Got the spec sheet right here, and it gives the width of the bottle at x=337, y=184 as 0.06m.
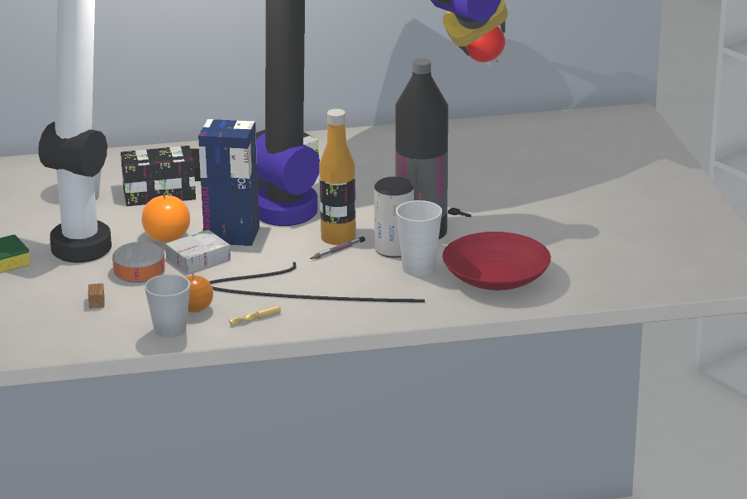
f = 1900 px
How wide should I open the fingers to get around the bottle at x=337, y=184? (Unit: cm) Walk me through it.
Real size = 6.0 cm (given)
There's nothing to calculate: the width is 6.0 cm.
